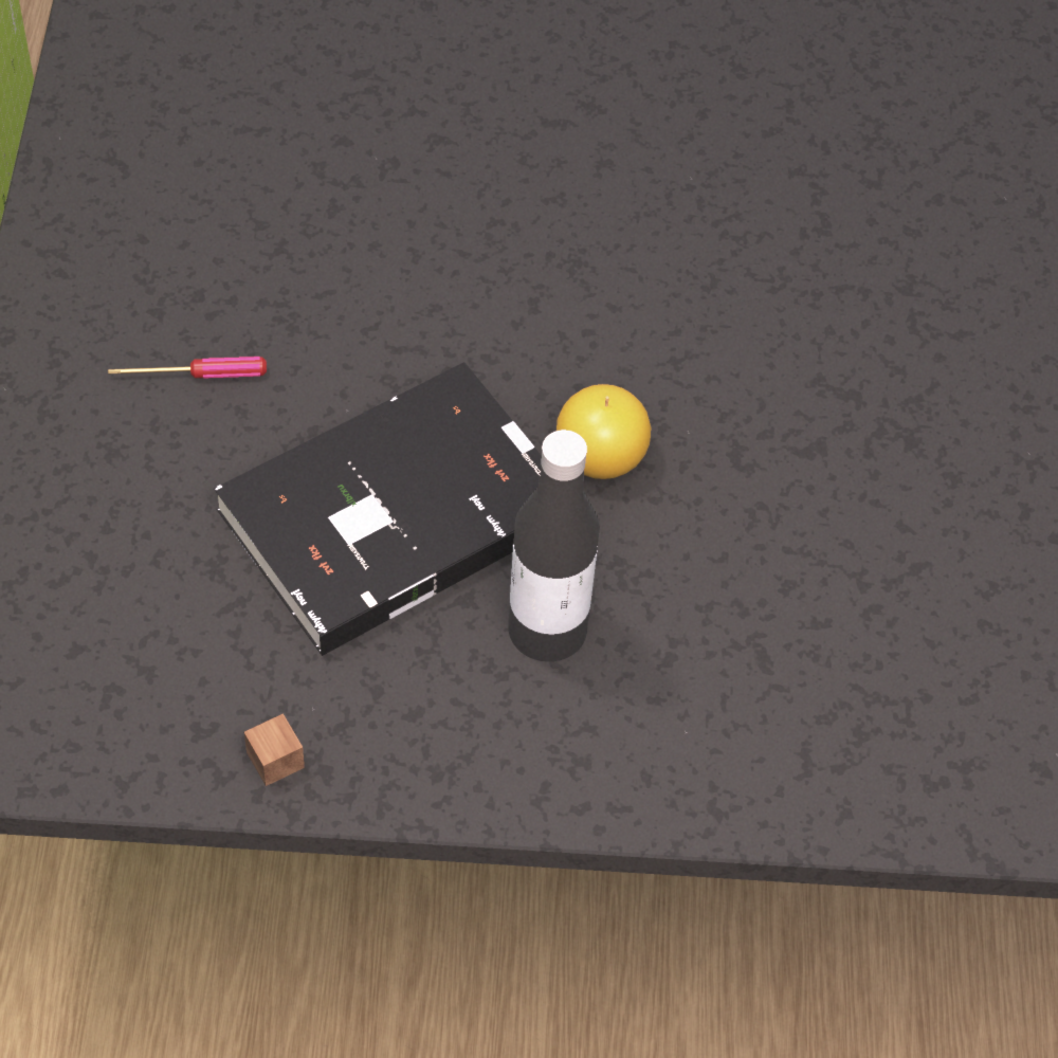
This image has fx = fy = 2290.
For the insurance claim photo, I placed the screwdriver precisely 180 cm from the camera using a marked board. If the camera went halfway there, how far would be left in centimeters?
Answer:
90
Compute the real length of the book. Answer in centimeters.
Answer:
23
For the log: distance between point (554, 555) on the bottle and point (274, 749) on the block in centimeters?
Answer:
24
